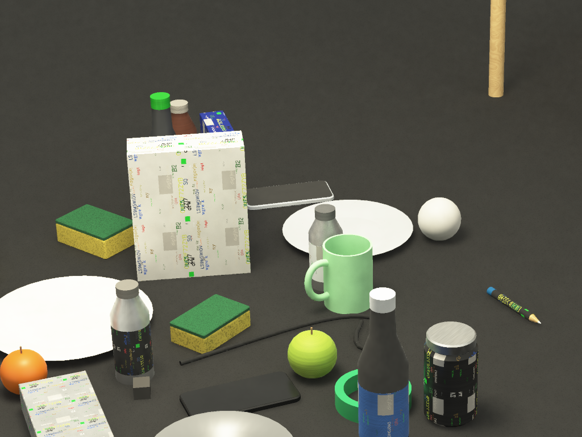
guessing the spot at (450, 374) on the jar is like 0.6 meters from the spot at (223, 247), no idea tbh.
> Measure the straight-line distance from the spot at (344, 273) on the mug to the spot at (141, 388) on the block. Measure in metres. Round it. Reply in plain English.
0.3 meters
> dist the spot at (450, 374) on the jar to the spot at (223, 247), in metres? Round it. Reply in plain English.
~0.5 meters
